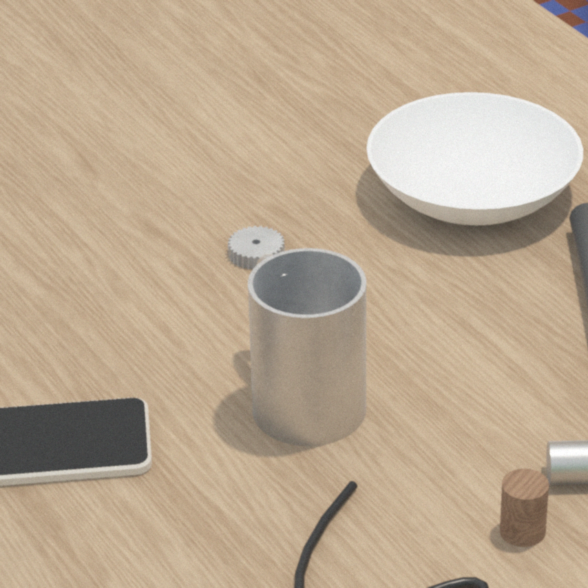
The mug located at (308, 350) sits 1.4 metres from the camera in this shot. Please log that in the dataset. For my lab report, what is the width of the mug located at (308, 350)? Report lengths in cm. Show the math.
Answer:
Distance = 140.0 cm, as given
Edge pixels: (250, 347), (365, 347)
Span in pixels = 365 - 250 = 115 px
Focal length ≈ 2230 px
Actual span = distance × span in pixels / focal length = 140.0 × 115 / 2230 = 7.2 cm
